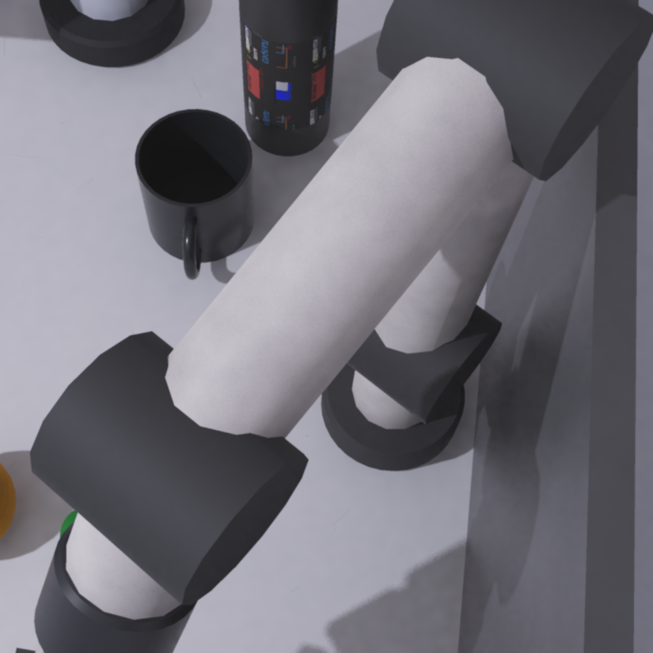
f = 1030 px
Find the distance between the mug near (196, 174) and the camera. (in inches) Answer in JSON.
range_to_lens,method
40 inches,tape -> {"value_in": 40}
